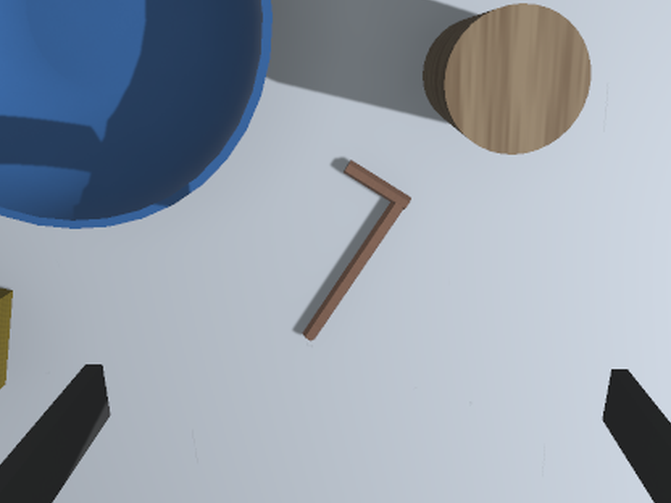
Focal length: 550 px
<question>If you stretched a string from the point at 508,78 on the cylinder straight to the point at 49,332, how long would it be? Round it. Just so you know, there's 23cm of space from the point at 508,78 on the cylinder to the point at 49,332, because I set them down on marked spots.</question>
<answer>Using the given value, 23cm.</answer>
